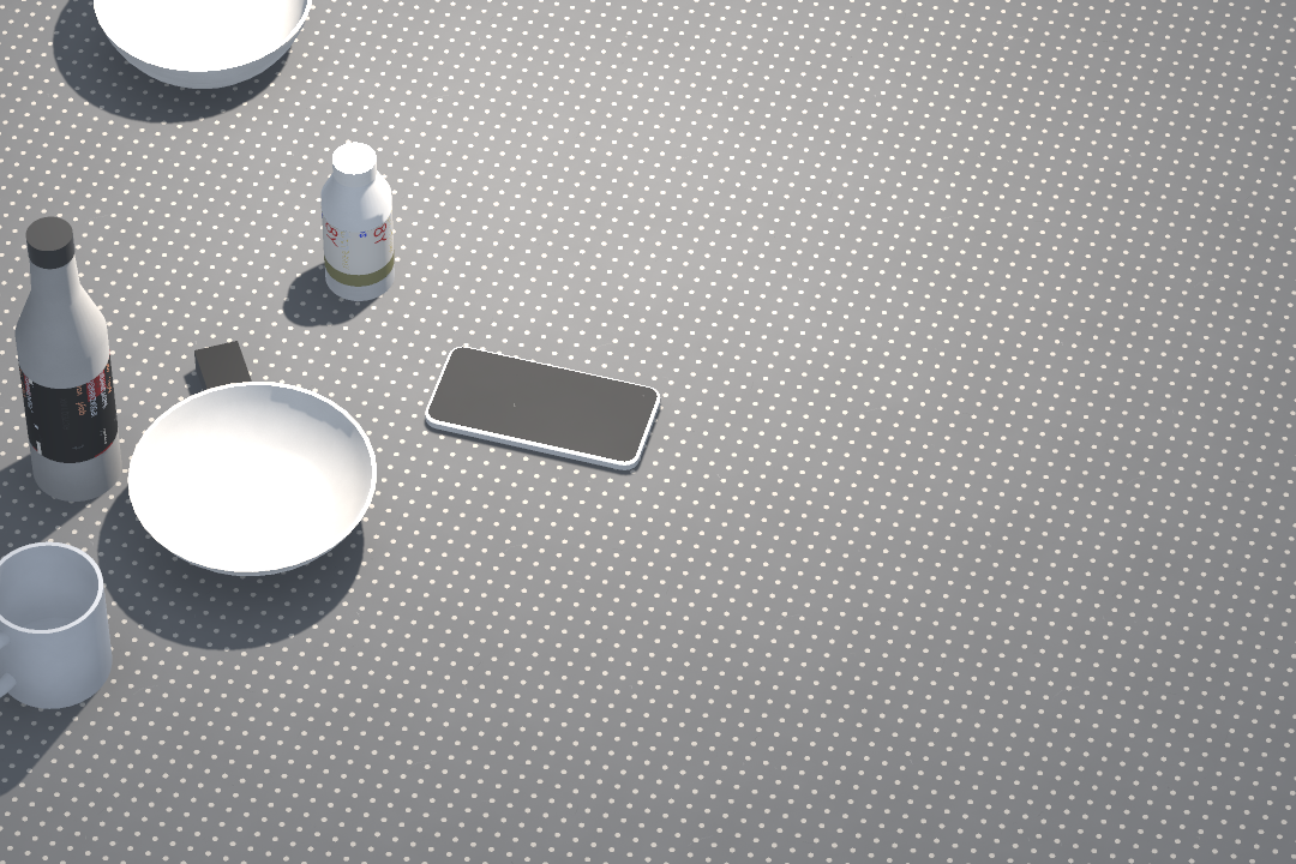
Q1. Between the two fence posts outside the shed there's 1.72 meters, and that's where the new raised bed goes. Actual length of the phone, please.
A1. 0.15 meters

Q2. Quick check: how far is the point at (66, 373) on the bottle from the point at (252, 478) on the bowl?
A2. 0.17 meters

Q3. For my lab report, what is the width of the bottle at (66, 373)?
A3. 0.06 meters

